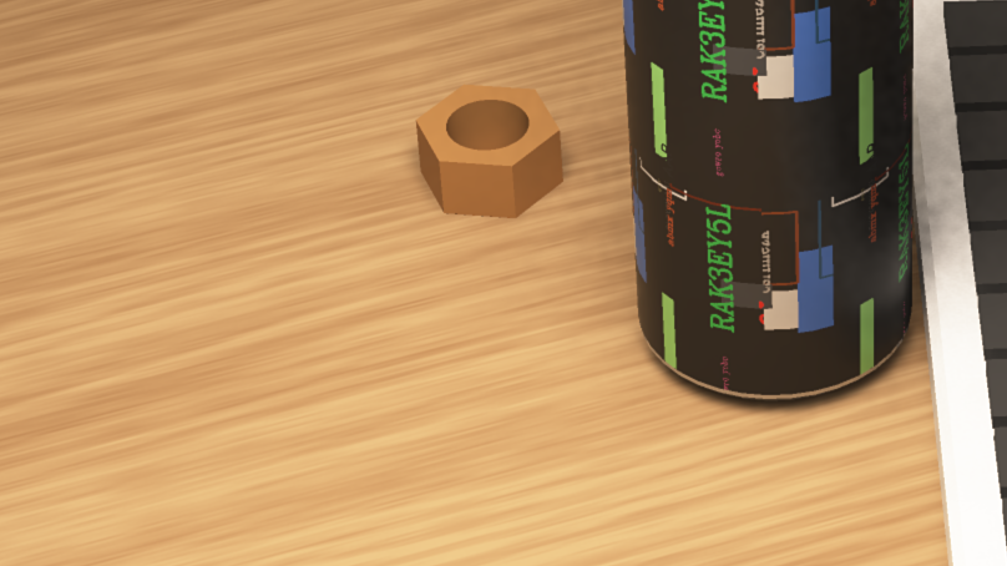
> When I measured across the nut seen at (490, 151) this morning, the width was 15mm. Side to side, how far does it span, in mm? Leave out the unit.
15
